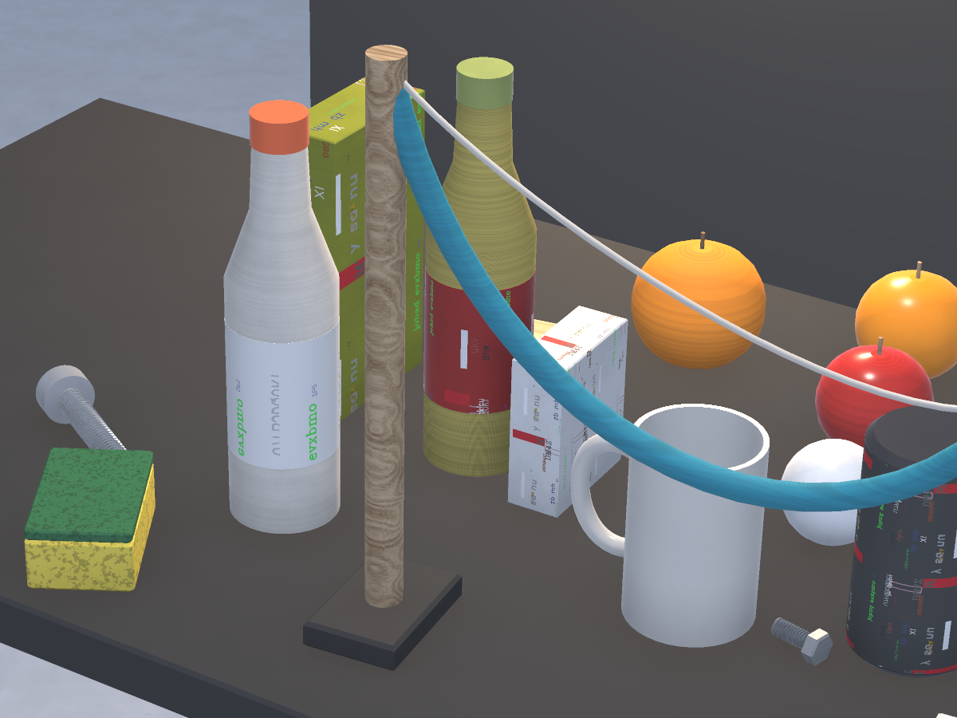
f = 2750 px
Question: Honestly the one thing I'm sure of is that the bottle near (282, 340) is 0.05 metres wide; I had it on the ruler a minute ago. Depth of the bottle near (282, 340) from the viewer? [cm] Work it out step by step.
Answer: Actual span ~ 5.0 cm (given)
Edges: (225, 317), (339, 316)
Span in the image = sqrt((339 - 225)**2 + (317 - 316)**2) = 114 px
Depth = focal length * actual span / span in the image = 2750 * 5.0 / 114 = 120.6 cm
